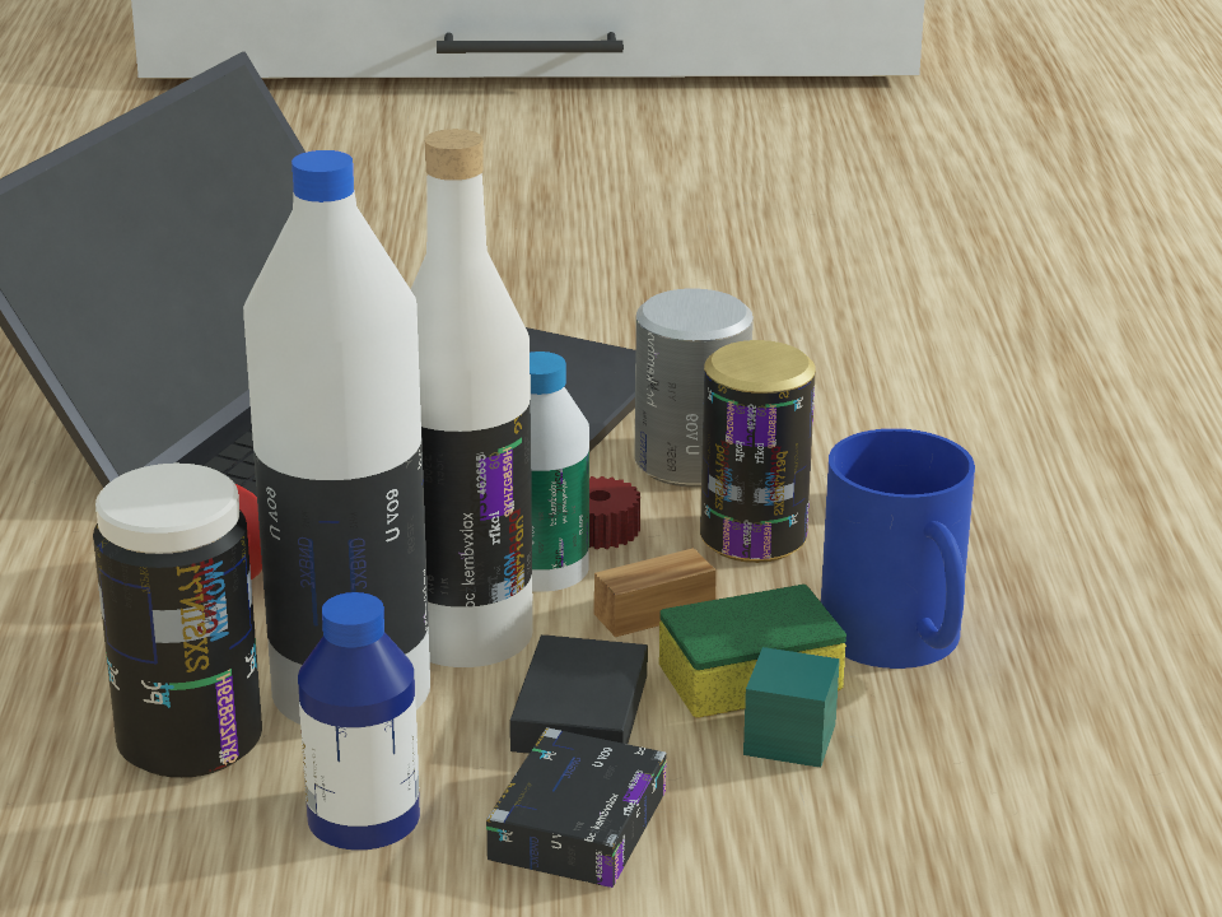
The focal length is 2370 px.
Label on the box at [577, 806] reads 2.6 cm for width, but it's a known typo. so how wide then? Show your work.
Depth ≈ 119.3 cm
Edge pixels: (506, 790), (648, 822)
Span in the image = √((648 − 506)² + (822 − 790)²) = 146 px
True span = depth × span in the image ÷ focal length = 119.3 × 146 ÷ 2370 = 7.3 cm
